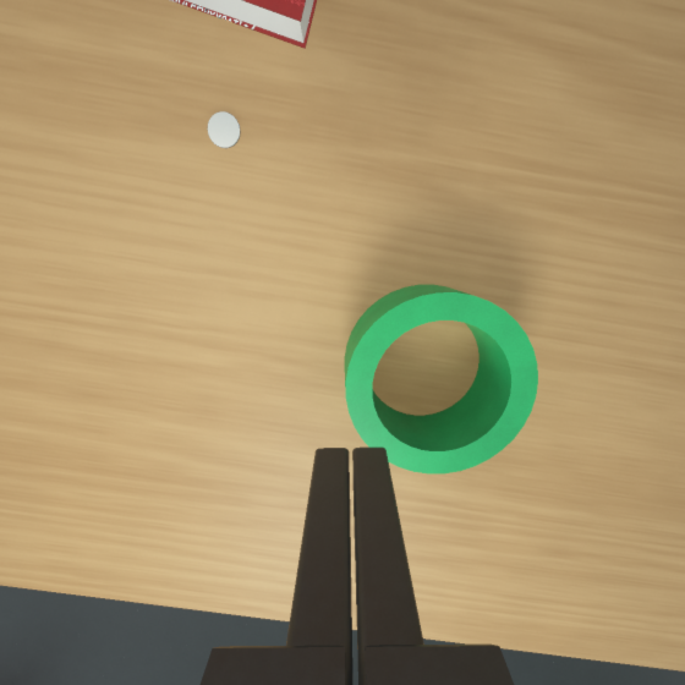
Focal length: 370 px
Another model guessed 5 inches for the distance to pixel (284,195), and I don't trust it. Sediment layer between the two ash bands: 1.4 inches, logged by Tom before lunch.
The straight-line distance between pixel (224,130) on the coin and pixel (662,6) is 10 inches.
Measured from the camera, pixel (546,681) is 48 inches away.
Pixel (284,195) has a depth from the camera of 9 inches.
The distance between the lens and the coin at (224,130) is 8 inches.
